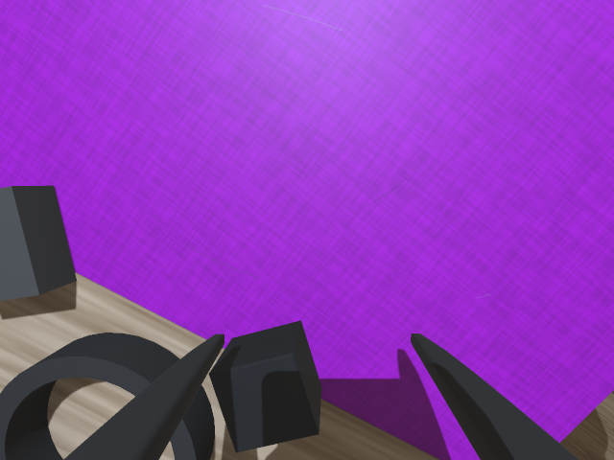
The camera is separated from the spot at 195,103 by 159 millimetres.
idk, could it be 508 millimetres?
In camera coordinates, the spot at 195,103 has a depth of 159 millimetres.
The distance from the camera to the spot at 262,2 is 152 millimetres.
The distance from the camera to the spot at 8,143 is 167 millimetres.
